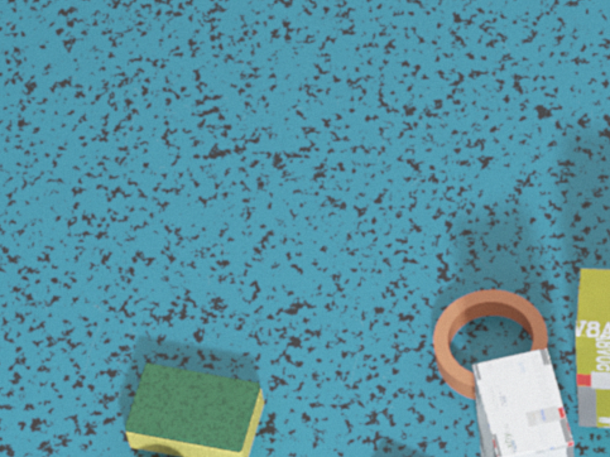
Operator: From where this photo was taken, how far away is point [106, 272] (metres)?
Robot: The camera sees point [106, 272] at a depth of 2.94 m.
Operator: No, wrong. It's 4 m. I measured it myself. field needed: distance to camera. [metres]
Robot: The camera is separated from point [106, 272] by 4 m.
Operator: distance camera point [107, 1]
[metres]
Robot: The camera is separated from point [107, 1] by 4.22 m.
